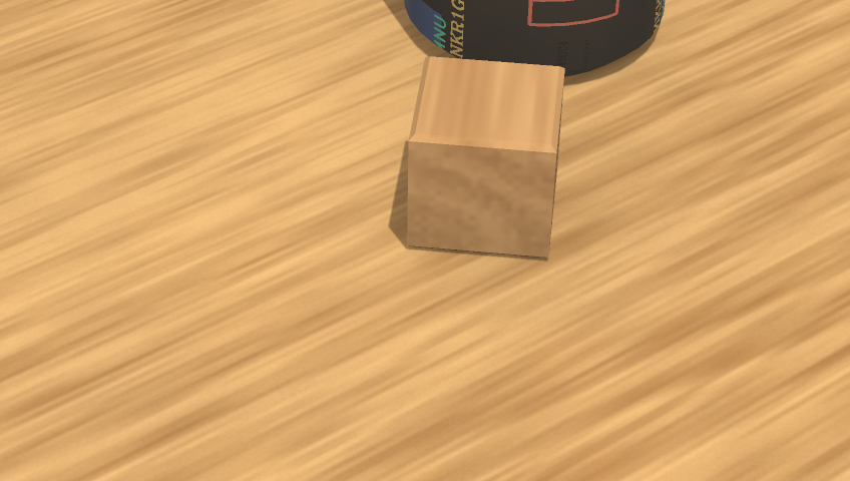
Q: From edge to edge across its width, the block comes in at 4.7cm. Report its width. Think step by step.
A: Actual size ≈ 4.7 cm (from the question)
So the width is 4.7 cm.
